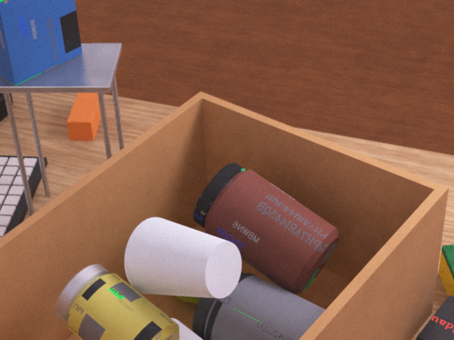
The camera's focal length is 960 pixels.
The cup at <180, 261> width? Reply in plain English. Roughly 62 mm.
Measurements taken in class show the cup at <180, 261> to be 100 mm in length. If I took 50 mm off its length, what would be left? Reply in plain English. Going by the figure you gave, it's 50 mm.
